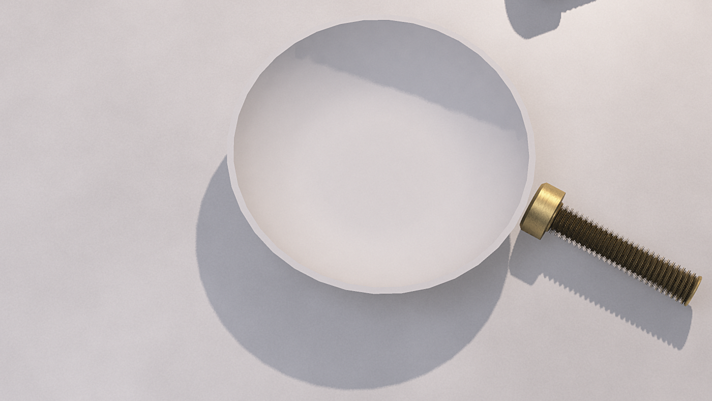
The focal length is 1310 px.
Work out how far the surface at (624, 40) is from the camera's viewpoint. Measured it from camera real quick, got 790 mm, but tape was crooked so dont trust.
656 mm

